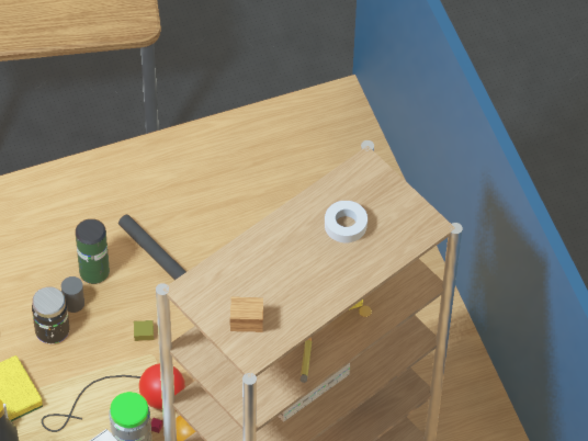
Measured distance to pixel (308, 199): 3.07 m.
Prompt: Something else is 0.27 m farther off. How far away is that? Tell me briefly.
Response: Going by the figure you gave, it's 3.34 m.

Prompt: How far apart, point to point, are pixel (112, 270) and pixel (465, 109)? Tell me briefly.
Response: It comes to 0.62 m.

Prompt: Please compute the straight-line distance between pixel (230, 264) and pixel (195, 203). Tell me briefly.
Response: I get 0.71 m.

